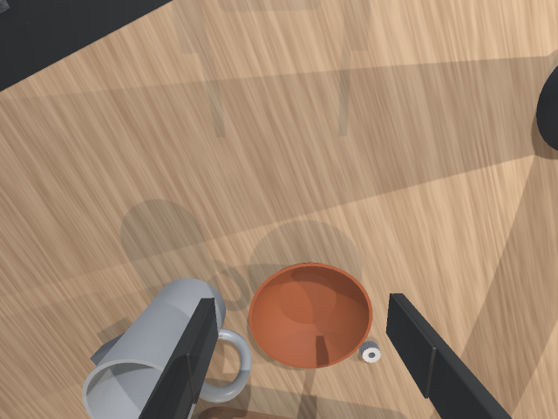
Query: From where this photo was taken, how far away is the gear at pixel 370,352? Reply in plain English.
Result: Roughly 0.257 metres from the viewpoint.
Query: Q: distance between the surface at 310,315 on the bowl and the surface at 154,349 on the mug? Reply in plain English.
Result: Somewhere around 0.151 metres.
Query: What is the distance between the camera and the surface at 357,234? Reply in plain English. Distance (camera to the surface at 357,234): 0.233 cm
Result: It looks closer to 0.233 metres, so I'd double-check that 0.233 cm.
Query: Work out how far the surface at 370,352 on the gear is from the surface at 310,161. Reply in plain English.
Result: I'd say 0.216 metres.
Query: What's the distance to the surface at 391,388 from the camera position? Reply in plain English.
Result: Estimated at 0.281 metres.
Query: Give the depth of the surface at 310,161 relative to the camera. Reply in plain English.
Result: Around 0.216 metres.
